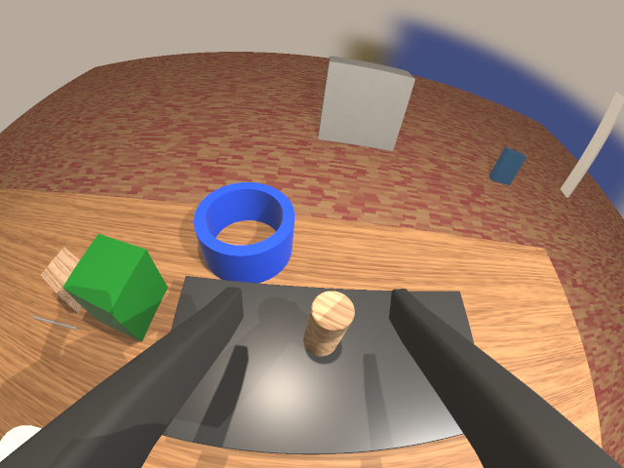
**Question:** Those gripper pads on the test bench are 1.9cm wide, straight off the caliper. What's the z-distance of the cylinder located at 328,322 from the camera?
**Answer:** Around 14.4cm.

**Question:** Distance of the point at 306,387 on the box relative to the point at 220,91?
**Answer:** Around 279.4cm.

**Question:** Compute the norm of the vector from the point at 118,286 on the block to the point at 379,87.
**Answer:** Around 172.9cm.

